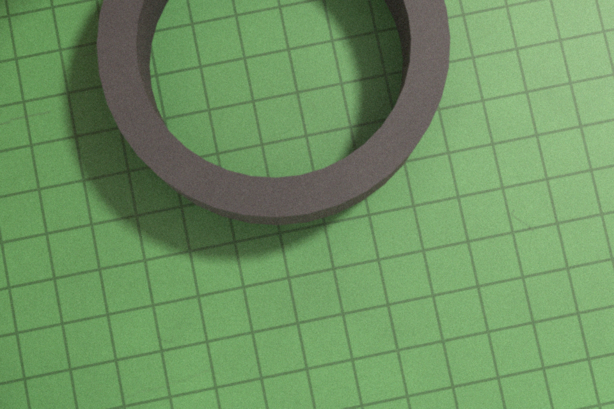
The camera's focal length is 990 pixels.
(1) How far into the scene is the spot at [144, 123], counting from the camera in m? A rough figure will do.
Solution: 0.27 m.
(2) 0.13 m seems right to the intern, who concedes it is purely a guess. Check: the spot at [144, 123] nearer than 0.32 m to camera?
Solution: Yep.
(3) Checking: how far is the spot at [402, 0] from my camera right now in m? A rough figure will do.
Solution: 0.28 m.
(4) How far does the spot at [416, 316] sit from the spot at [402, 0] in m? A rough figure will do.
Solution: 0.09 m.
